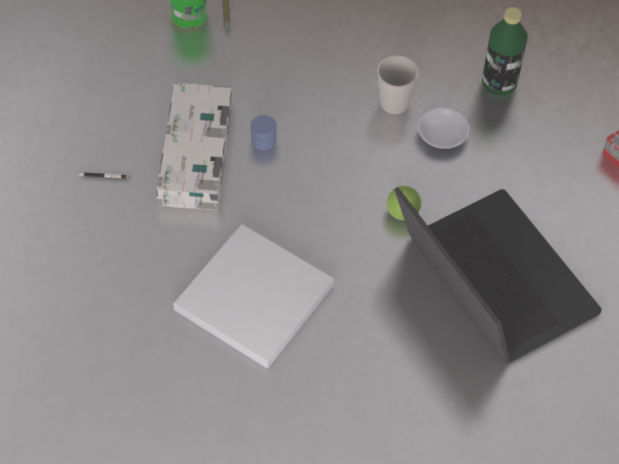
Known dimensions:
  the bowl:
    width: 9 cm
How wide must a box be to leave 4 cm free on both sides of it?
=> It works out to 17 cm.
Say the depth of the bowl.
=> The camera is 254 cm from the bowl.
